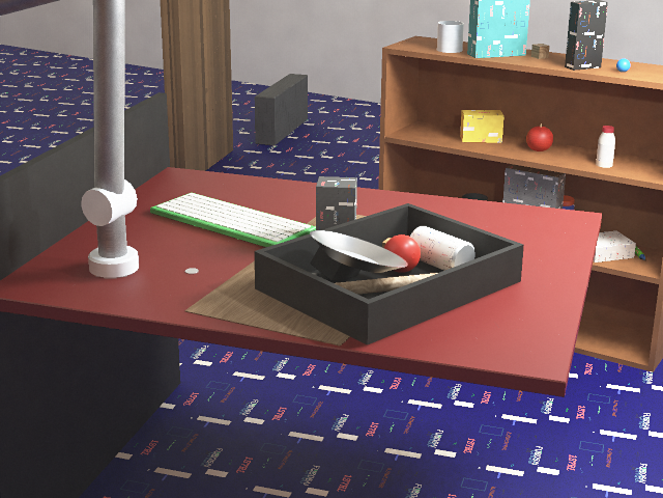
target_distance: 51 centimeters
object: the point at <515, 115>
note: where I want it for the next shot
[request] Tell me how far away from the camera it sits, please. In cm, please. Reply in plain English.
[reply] 320 cm from the camera.
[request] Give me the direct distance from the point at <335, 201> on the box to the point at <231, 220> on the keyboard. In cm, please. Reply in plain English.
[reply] Around 26 cm, point to point.
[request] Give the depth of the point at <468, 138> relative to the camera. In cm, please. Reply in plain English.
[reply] The point at <468, 138> sits about 315 cm away.
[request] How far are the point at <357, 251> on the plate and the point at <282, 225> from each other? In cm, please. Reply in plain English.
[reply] I get 30 cm.
